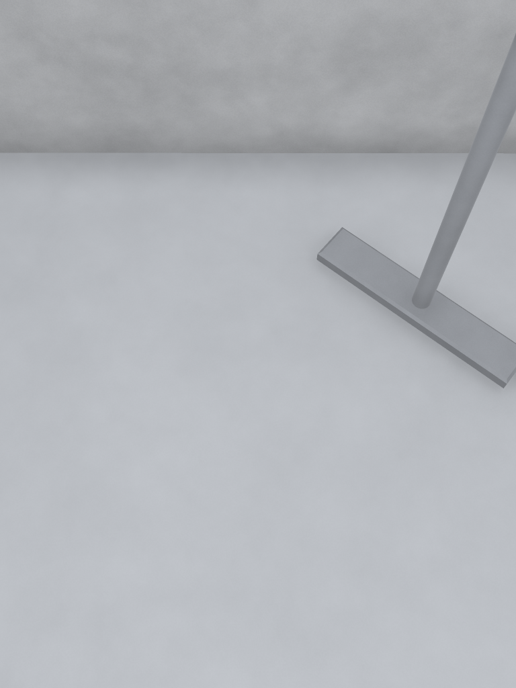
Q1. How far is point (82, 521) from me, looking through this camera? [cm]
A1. 49.2 centimetres

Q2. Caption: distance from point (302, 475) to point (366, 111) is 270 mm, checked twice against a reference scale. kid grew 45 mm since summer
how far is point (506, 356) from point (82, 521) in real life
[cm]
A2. 29.9 centimetres

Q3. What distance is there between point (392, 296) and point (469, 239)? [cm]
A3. 8.6 centimetres

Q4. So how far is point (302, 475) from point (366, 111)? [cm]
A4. 27 centimetres

